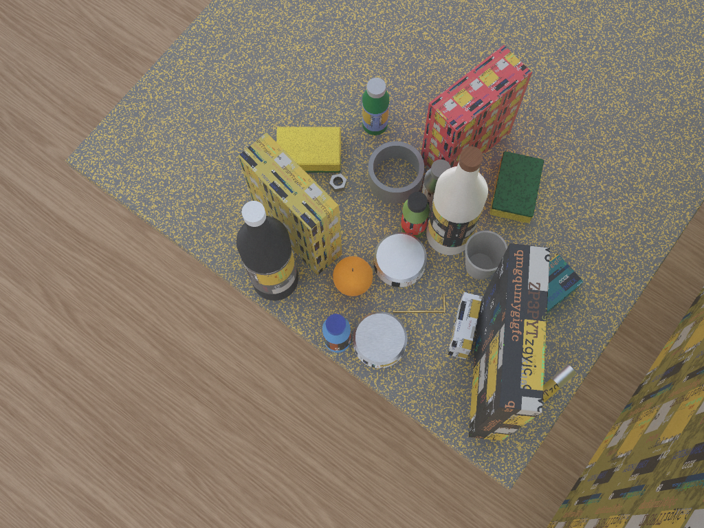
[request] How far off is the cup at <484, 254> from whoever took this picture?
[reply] 141.7 cm
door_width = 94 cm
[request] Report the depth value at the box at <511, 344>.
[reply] 105.6 cm
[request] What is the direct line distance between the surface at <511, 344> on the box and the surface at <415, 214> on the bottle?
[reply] 35 cm
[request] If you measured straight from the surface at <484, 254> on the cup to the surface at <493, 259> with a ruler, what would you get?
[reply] 1.9 cm
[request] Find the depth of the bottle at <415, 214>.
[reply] 134.4 cm
